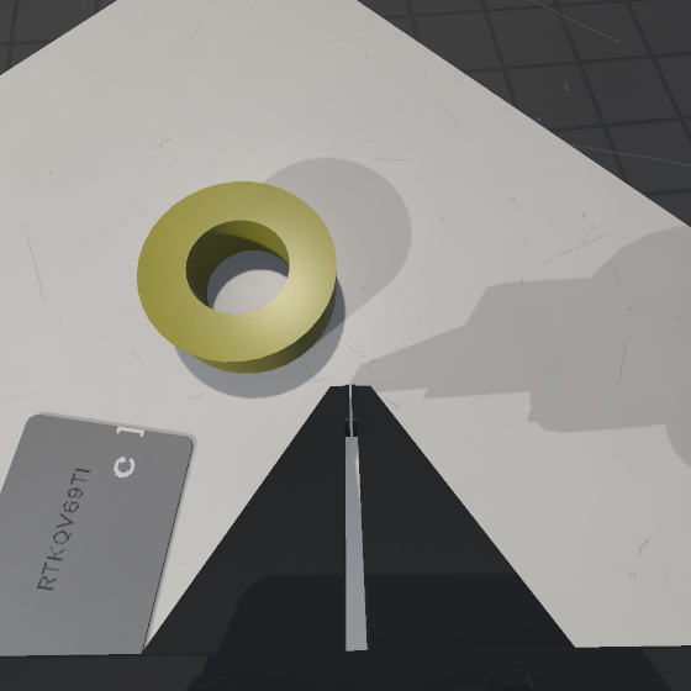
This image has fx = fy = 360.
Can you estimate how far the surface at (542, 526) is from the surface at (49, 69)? 0.259 m
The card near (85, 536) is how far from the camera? 0.107 m
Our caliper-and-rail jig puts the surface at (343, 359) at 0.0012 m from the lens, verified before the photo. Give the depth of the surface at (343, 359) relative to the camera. That 0.0012 m doesn't fit this picture. I'd estimate 0.124 m.
